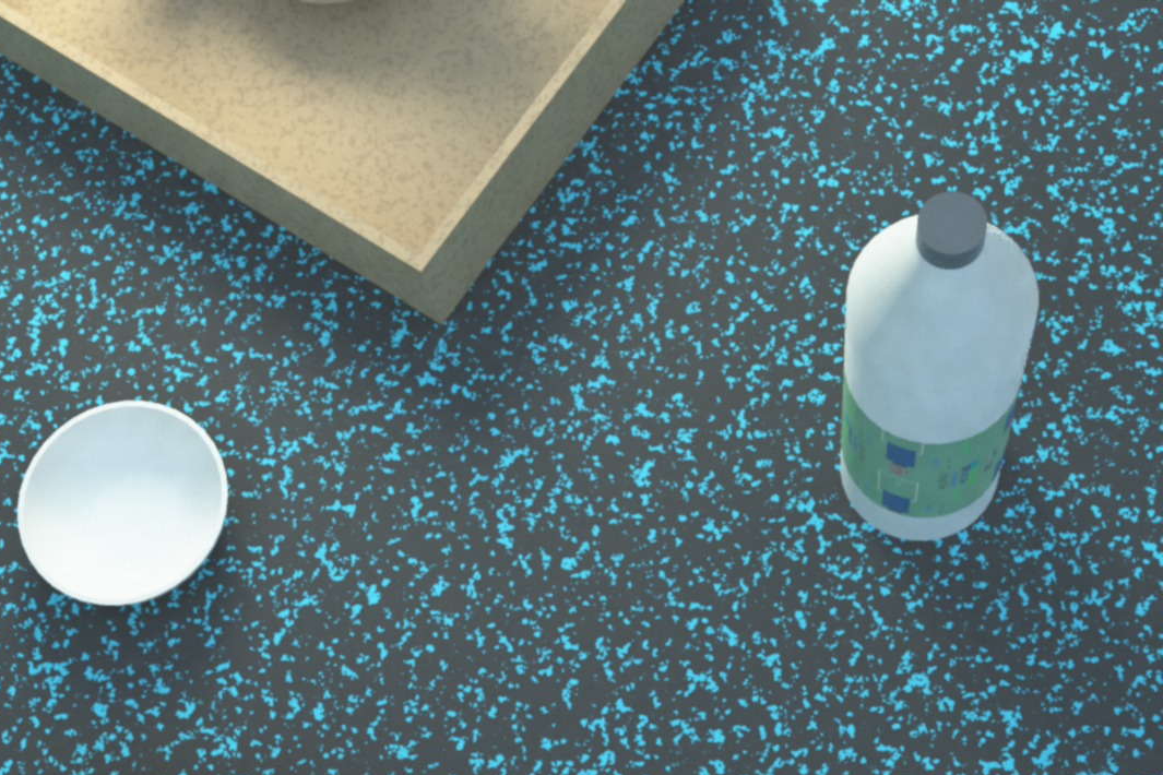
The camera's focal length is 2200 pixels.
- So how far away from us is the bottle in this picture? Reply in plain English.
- The bottle is at a depth of 100.4 centimetres.
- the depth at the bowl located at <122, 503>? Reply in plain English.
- Relative to the camera, the bowl located at <122, 503> sits at a depth of 129.3 centimetres.
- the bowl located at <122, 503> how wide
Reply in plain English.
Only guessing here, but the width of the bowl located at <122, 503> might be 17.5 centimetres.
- The bowl located at <122, 503> has a width of 12.1 centimetres.
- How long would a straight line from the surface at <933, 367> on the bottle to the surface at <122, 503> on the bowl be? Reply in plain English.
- The direct distance between the surface at <933, 367> on the bottle and the surface at <122, 503> on the bowl works out to 51.5 centimetres.
